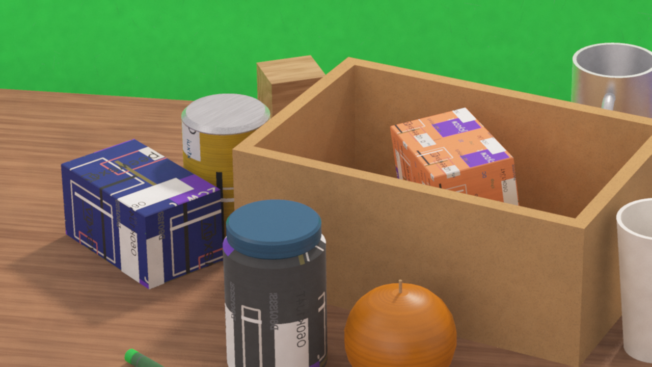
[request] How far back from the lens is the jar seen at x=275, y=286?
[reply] 5.7 feet
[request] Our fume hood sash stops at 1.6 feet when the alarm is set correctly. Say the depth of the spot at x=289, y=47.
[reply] 8.1 feet
